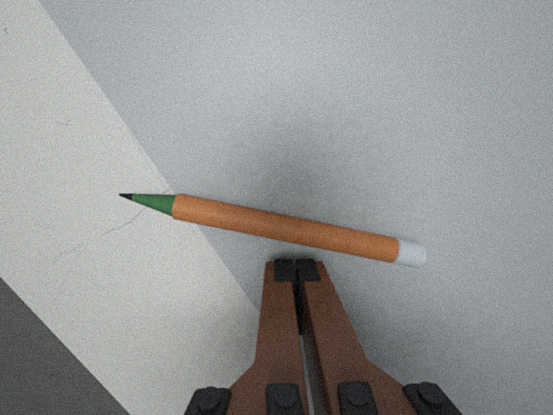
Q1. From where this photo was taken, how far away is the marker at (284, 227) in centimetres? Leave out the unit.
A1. 10.4

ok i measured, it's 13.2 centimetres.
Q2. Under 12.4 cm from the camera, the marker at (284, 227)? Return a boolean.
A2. False

